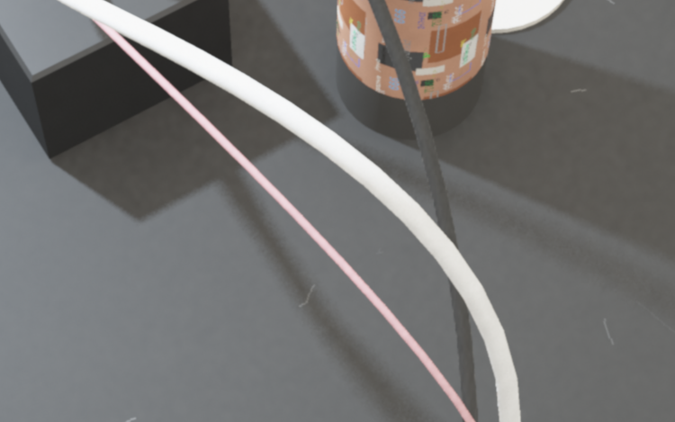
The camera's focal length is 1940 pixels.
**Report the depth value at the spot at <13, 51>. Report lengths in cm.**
90.9 cm

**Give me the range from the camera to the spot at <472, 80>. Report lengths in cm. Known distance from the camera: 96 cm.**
96 cm

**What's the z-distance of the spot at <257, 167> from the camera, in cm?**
97.6 cm

